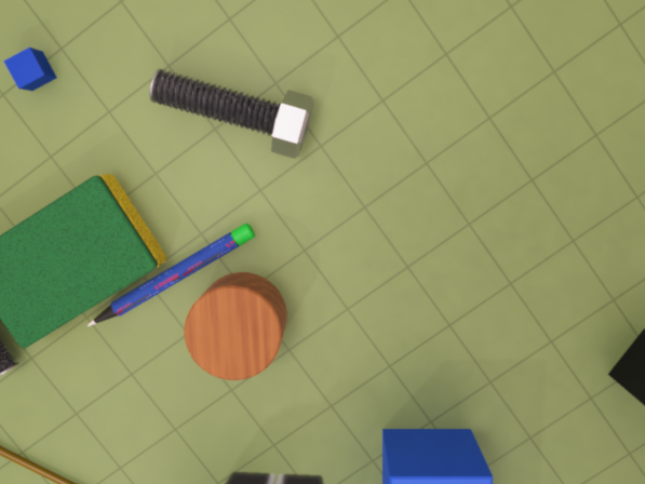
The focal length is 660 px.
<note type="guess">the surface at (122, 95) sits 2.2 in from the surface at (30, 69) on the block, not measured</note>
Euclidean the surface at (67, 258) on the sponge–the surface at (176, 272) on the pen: 2.4 in
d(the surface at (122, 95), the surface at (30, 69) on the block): 2 in
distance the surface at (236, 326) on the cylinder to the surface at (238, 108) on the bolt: 4.7 in
